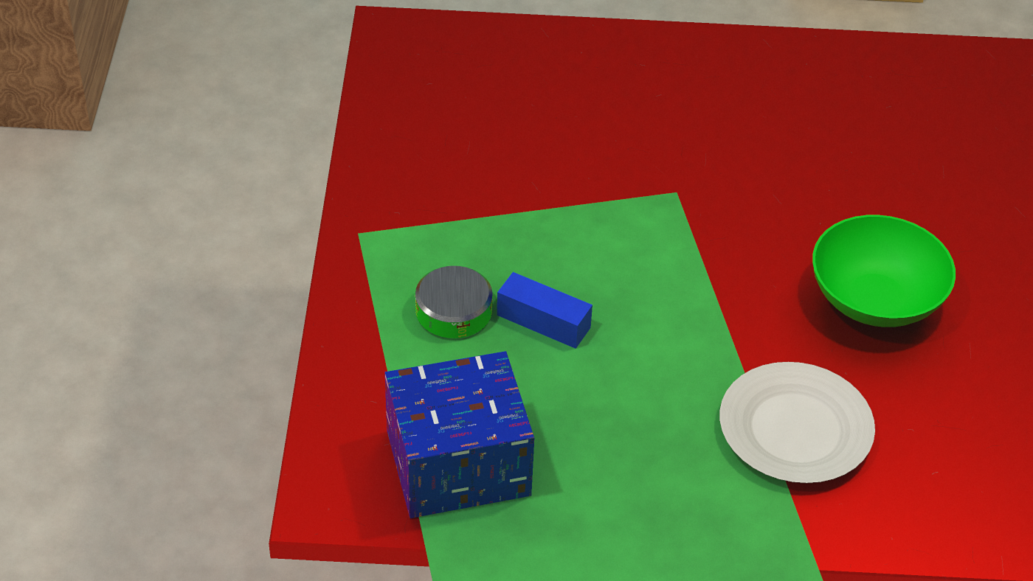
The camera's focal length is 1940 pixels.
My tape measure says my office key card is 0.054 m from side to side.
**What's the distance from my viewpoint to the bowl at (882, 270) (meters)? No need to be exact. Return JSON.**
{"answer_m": 2.2}

